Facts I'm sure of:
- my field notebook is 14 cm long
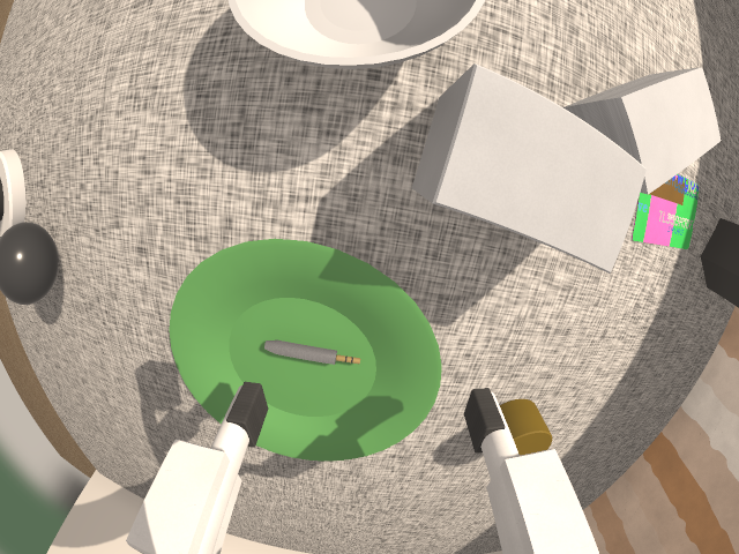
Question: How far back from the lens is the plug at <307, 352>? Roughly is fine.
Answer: 16 cm

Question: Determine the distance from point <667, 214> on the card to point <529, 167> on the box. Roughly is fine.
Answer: 17 cm

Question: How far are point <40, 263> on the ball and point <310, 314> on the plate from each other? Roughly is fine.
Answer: 22 cm

